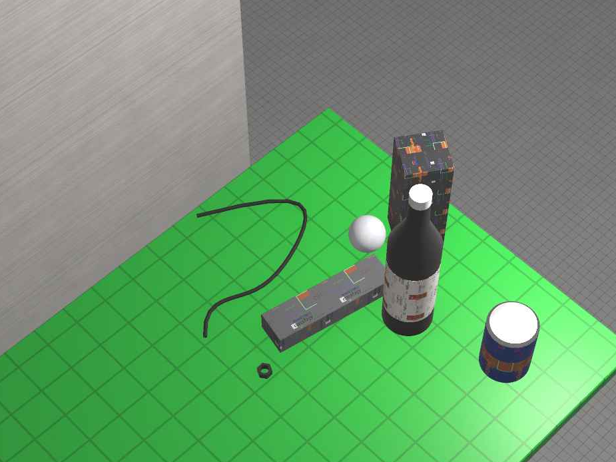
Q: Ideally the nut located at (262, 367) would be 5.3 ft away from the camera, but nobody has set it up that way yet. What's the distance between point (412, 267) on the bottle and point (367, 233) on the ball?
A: 0.7 ft
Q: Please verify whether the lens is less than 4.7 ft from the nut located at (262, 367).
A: No
